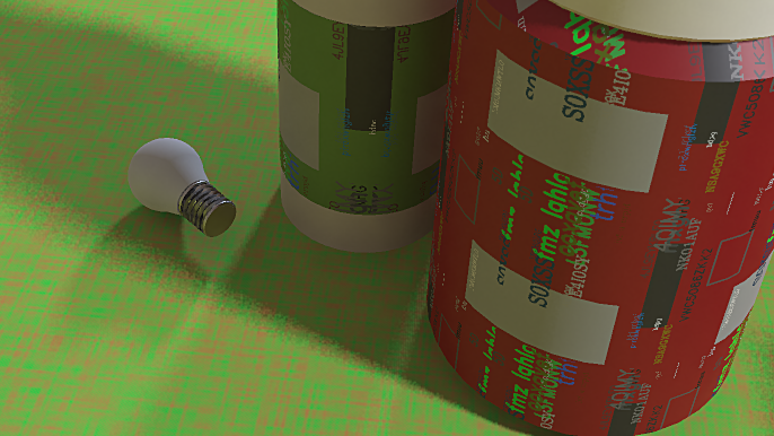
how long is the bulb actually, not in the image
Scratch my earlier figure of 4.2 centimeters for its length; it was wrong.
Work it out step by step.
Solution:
Depth ≈ 31.0 cm
Edges: (132, 158), (235, 207)
Size in pixels = √((235 - 132)² + (207 - 158)²) = 114 px
Focal length ≈ 1100 px
Actual size = depth · size in pixels / focal length = 31.0 · 114 / 1100 = 3.2 cm
